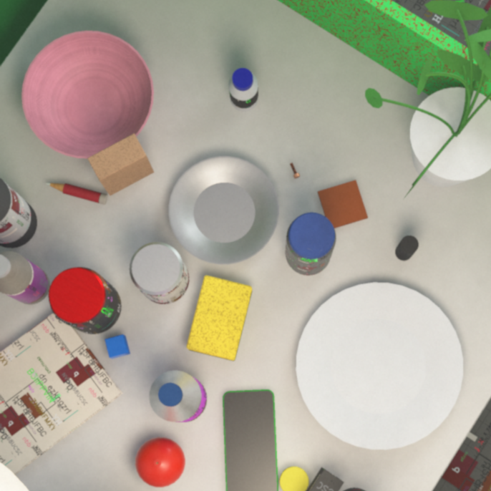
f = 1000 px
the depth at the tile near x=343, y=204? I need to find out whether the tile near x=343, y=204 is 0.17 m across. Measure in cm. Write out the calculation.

True span ≈ 5.9 cm
Edges: (323, 210), (361, 199)
Apparent span = √((361 - 323)² + (210 - 199)²) = 40 px
Depth = focal length · true span / apparent span = 1000 · 5.9 / 40 = 147.5 cm
